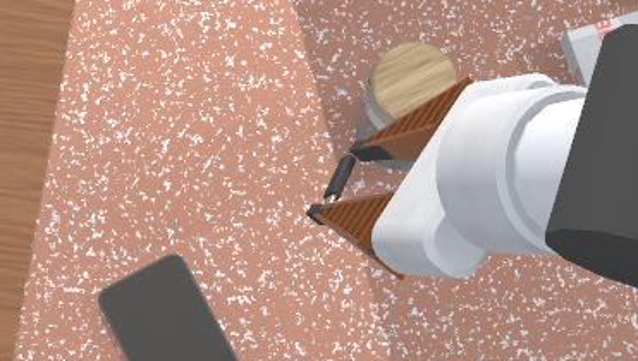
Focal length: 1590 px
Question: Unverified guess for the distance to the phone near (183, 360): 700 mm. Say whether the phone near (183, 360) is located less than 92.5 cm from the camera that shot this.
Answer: nope

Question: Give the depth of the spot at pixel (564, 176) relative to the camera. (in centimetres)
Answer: 61.7

